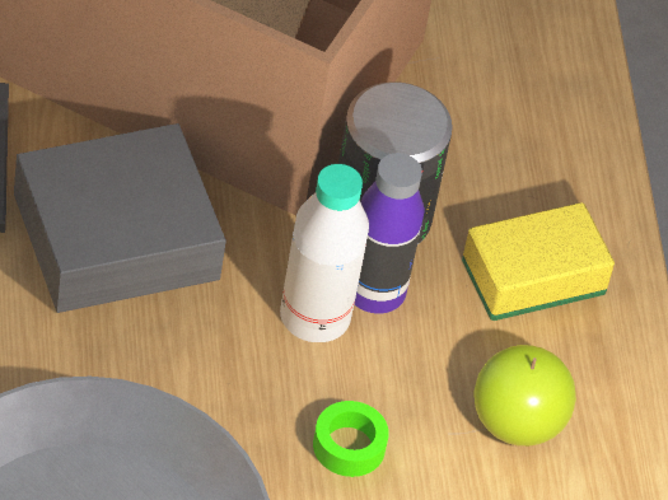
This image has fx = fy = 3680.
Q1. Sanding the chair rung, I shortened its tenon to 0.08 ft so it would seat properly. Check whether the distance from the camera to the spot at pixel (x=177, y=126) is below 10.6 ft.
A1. yes

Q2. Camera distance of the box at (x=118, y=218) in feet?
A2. ~8.4 ft

